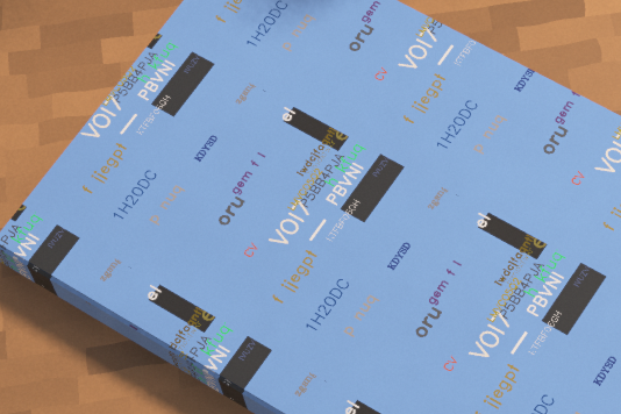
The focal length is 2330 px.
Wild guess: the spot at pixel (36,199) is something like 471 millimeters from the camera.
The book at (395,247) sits 626 millimeters from the camera.
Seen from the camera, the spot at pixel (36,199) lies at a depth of 645 millimeters.
